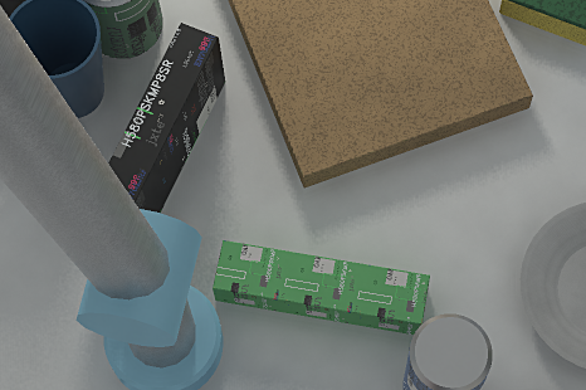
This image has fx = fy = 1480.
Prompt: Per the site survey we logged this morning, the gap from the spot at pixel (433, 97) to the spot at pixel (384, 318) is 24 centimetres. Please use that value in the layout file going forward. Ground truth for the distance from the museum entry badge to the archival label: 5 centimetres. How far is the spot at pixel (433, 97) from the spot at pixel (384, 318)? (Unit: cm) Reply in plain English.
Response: According to the information above, 24 centimetres.

